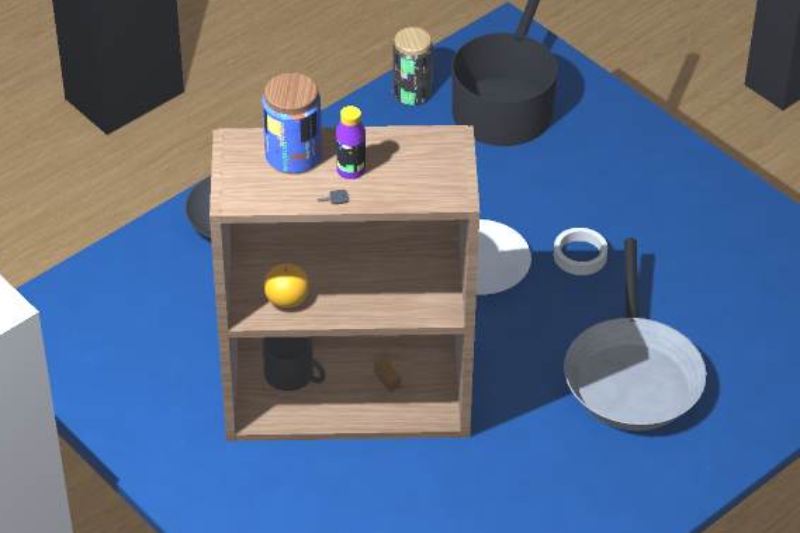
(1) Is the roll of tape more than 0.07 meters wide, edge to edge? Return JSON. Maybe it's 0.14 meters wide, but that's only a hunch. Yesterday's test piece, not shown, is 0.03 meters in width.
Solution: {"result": true}
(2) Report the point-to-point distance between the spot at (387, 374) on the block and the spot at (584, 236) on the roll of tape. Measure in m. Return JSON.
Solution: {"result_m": 0.51}
